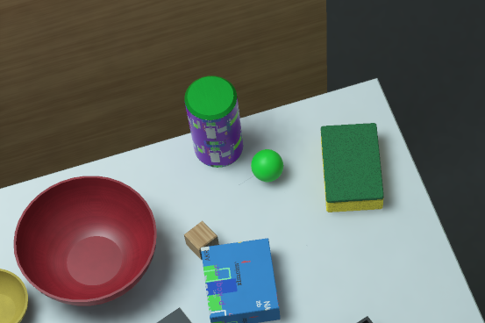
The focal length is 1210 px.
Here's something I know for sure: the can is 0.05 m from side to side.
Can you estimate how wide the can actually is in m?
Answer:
0.05 m.
